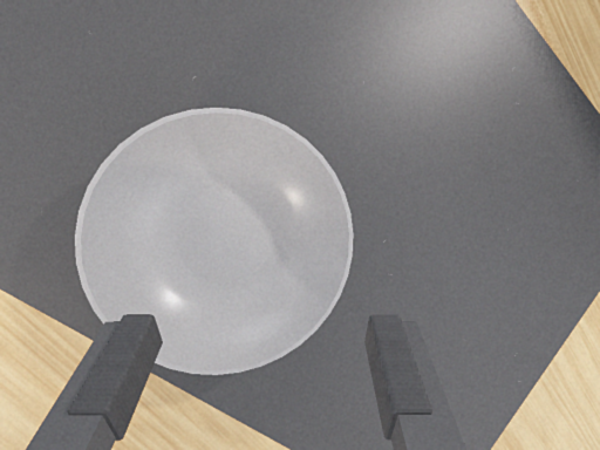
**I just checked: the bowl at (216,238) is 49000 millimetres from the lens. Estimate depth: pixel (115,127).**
Approximately 228 millimetres

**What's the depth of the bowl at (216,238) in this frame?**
That 49000 millimetres doesn't fit this picture. I'd estimate 249 millimetres.

